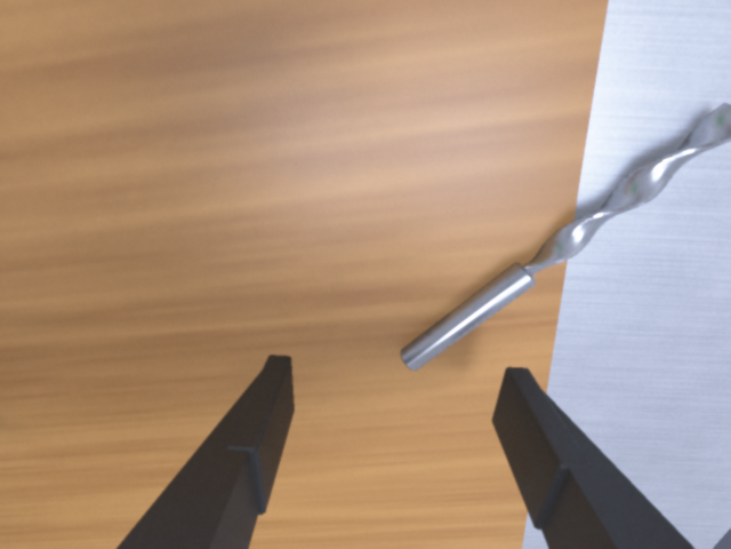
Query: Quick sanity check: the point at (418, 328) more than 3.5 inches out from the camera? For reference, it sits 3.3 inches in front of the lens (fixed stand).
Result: no
